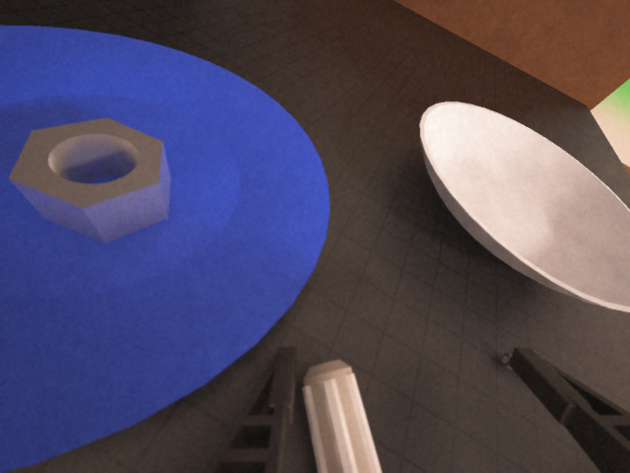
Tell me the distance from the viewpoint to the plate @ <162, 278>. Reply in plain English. It's 92 millimeters away.
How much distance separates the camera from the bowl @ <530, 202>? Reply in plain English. Estimated at 202 millimeters.
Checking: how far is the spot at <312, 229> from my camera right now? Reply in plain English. I'd say 112 millimeters.
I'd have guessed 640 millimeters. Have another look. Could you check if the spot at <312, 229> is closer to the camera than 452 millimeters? yes
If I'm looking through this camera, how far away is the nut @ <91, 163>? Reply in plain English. Depth: 100 millimeters.
